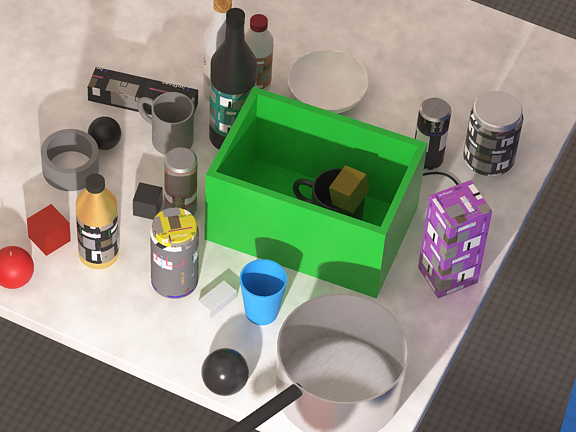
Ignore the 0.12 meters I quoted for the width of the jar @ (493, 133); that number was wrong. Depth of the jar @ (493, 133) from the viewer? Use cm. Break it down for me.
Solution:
Real span ≈ 8.6 cm
Opposite edges: (467, 128), (518, 138)
Apparent span = √((518 - 467)² + (138 - 128)²) = 52 px
Focal length ≈ 2050 px
Depth = focal length × real span / apparent span = 2050 × 8.6 / 52 = 339.0 cm
